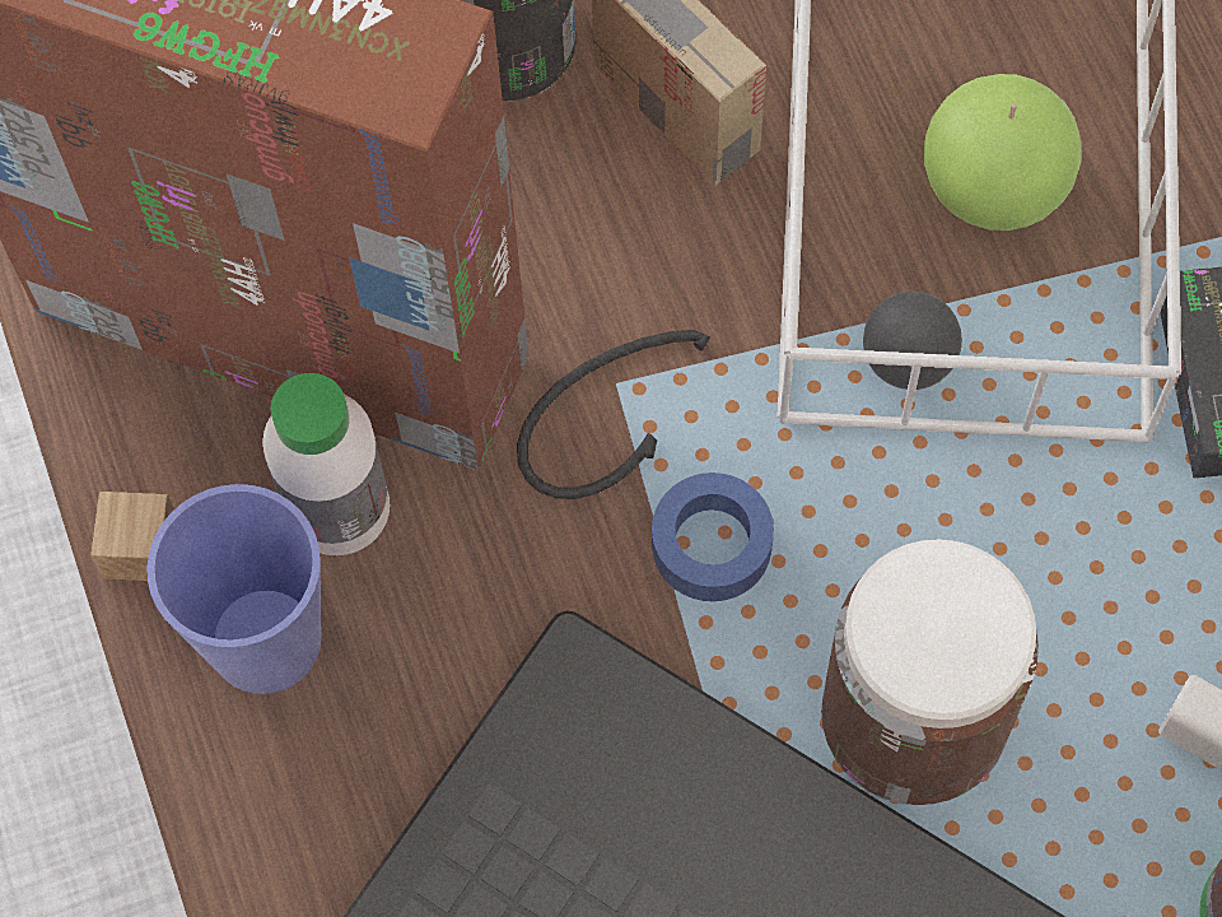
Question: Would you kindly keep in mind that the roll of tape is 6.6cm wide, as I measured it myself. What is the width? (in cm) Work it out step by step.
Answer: True size = 6.6 cm (from the question)
Answer: 6.6 cm
